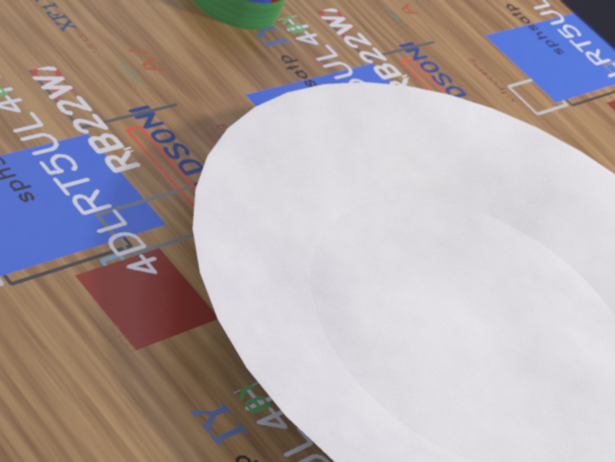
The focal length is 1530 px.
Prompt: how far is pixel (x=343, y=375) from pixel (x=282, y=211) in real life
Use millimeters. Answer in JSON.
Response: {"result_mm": 76}

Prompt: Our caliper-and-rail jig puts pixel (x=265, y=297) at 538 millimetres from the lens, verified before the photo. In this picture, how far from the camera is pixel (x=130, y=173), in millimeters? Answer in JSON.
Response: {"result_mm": 577}

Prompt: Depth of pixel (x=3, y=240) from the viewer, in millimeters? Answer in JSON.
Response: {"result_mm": 526}

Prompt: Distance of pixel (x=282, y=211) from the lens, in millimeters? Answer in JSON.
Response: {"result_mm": 579}

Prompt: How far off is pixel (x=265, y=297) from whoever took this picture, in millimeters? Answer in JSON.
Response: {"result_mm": 538}

